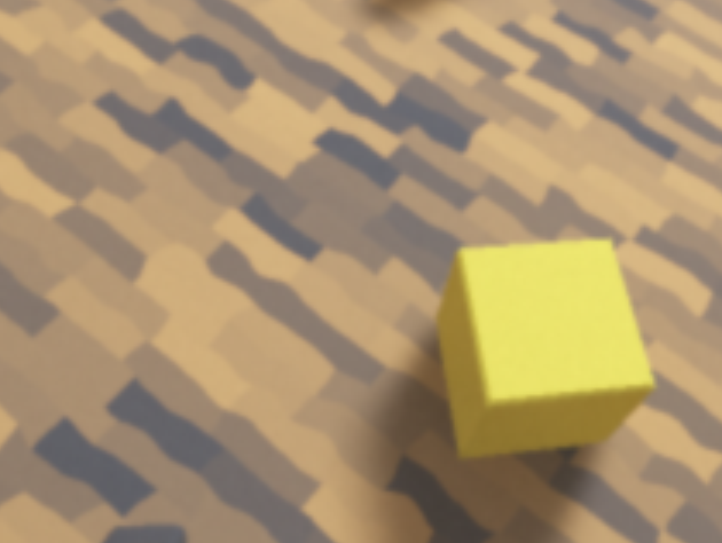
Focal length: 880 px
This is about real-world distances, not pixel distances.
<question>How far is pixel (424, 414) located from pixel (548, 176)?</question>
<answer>3.6 inches.</answer>
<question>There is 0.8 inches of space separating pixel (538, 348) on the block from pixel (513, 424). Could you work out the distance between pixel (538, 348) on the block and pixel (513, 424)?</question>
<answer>0.8 inches.</answer>
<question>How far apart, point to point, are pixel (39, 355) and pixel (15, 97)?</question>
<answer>3.5 inches.</answer>
